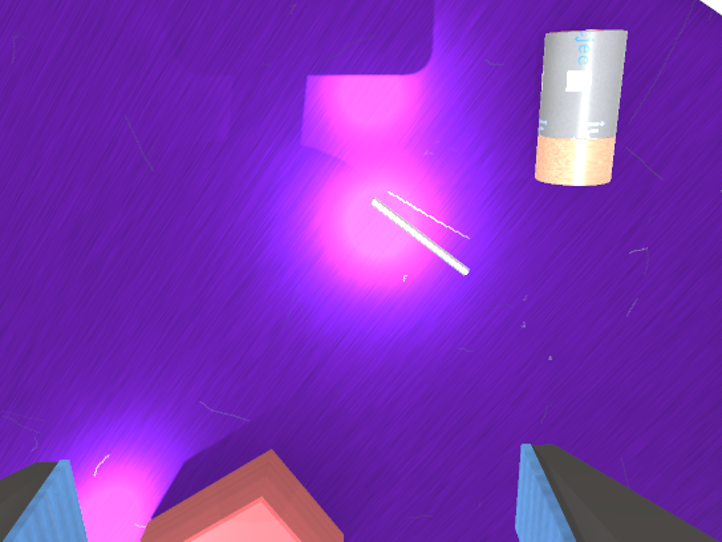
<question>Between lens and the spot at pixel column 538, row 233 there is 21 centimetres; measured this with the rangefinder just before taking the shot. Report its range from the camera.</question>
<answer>21 centimetres</answer>
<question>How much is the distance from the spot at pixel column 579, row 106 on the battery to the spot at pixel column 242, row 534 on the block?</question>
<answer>about 18.1 centimetres</answer>
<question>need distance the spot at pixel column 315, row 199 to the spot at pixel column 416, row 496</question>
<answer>about 12.9 centimetres</answer>
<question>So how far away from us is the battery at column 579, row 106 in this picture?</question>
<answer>about 17.4 centimetres</answer>
